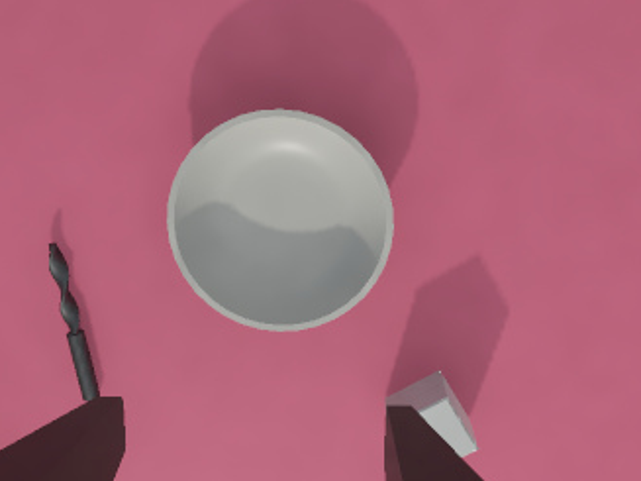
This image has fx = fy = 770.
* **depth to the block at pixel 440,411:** 0.339 m
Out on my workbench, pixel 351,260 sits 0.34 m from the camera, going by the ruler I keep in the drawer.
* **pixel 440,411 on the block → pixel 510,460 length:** 0.064 m
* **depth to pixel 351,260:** 0.34 m
